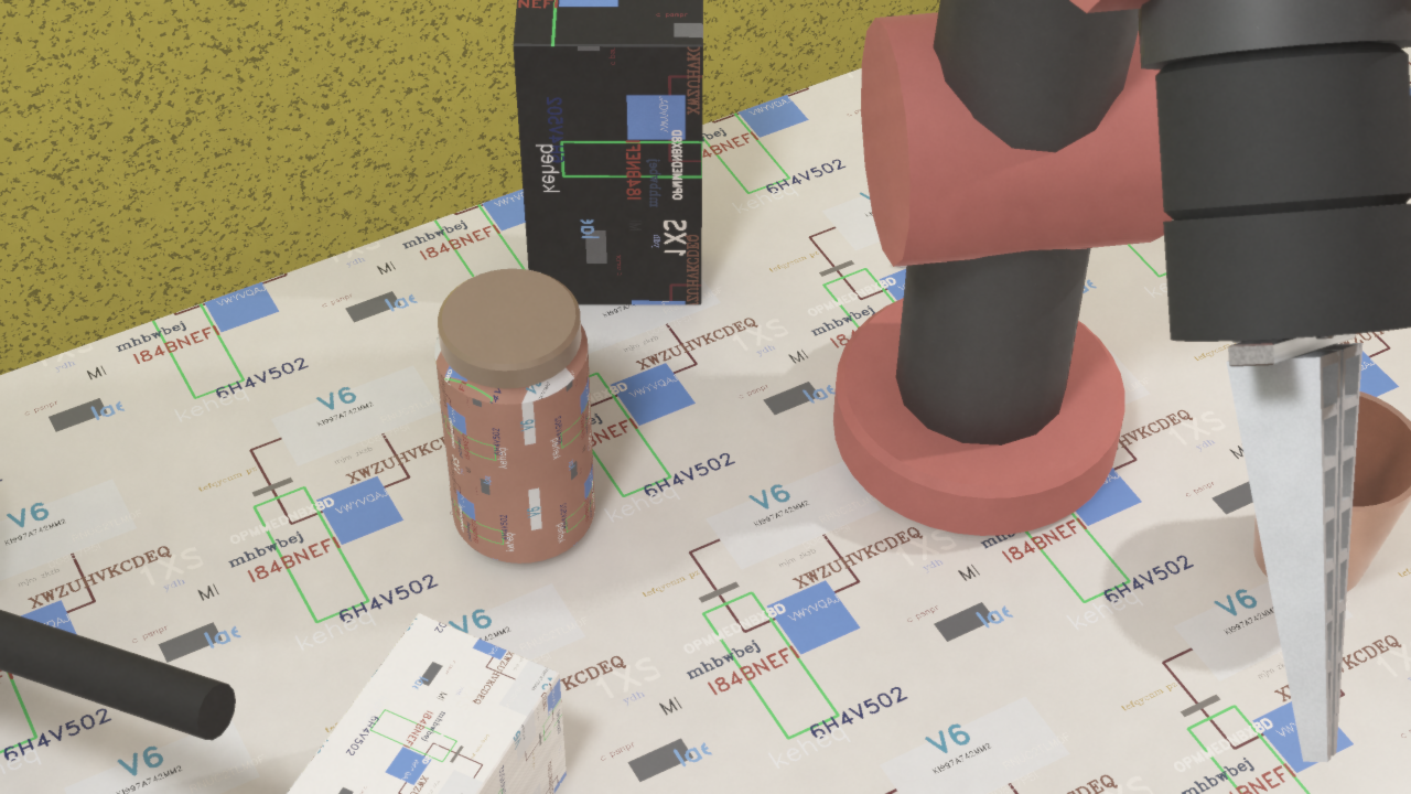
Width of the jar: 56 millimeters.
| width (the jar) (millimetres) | 56 |
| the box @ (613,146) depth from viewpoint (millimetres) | 975 |
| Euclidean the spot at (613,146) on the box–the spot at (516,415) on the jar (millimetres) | 153 |
